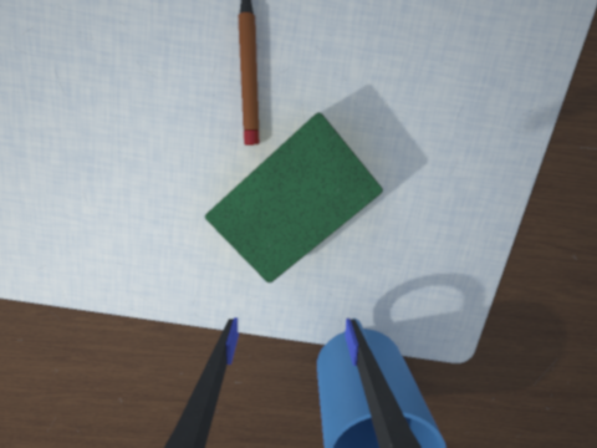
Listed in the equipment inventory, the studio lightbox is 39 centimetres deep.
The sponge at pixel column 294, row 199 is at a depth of 23.2 centimetres.
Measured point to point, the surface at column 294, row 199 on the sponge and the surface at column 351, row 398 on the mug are 14.8 centimetres apart.
